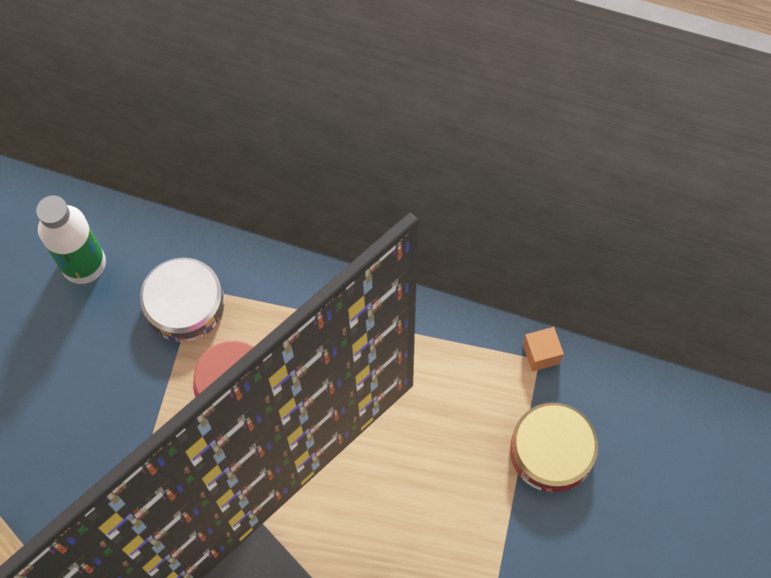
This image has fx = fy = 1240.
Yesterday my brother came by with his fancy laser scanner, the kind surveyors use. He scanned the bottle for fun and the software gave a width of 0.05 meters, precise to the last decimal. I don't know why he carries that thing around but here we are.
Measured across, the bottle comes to 0.05 meters.
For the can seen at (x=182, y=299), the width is 0.09 meters.
